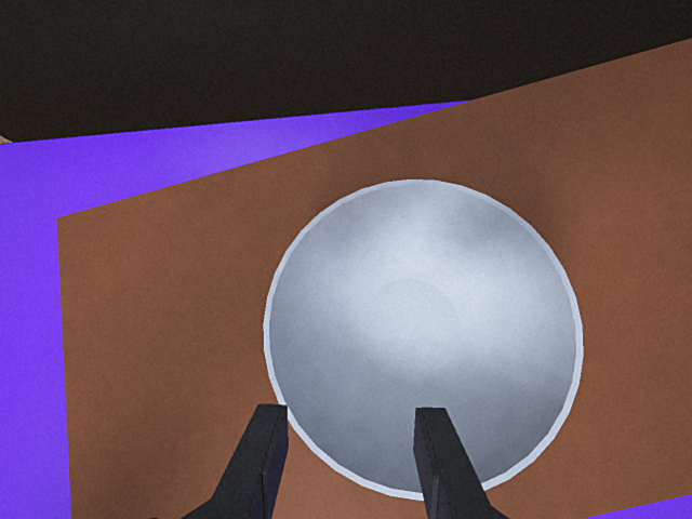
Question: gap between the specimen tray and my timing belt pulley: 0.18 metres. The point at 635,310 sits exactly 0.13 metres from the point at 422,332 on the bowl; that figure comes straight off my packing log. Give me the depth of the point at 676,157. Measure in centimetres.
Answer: The camera is 23.6 centimeters from the point at 676,157.

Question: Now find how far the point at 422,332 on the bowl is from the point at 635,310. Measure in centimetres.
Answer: 13 centimeters

